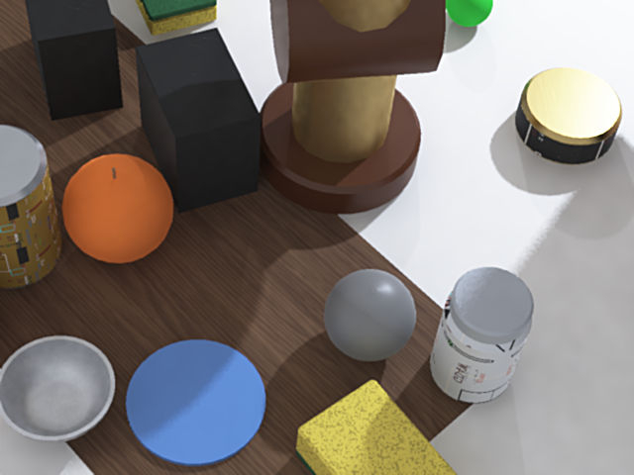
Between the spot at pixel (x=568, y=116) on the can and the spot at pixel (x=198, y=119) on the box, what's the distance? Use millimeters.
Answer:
About 312 millimetres.
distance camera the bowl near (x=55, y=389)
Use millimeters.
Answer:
Around 880 millimetres.
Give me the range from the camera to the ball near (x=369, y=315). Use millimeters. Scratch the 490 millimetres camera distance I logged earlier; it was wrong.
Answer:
Close to 864 millimetres.
